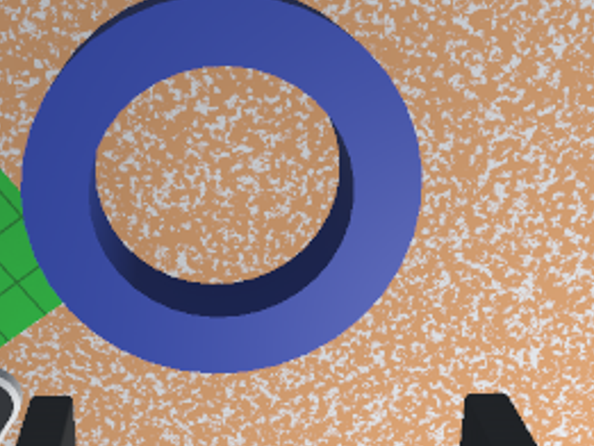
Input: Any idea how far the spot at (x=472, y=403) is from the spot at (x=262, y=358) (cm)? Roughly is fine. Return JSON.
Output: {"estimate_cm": 14}
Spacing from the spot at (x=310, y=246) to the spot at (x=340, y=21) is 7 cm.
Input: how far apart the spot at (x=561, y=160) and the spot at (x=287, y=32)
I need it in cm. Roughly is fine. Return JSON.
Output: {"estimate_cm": 10}
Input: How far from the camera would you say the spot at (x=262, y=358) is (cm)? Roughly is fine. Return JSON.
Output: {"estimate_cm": 28}
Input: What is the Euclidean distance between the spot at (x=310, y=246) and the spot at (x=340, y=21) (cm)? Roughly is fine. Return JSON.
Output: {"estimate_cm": 7}
